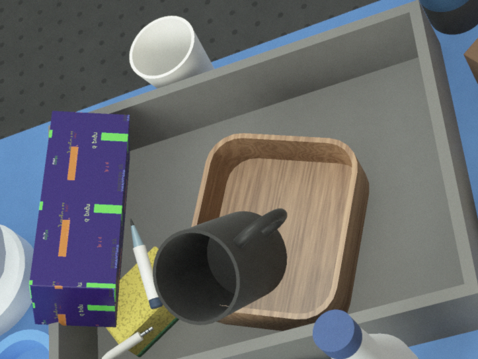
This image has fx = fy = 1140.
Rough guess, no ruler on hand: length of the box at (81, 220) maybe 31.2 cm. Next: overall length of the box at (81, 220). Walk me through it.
Distance from the camera ~ 109.6 cm
Endpoints: (71, 325), (88, 113)
Size in the image = sqrt((88 - 71)**2 + (325 - 113)**2) = 213 px
Physical size = distance from the camera * size in the image / focal length = 109.6 * 213 / 1140 = 20.5 cm
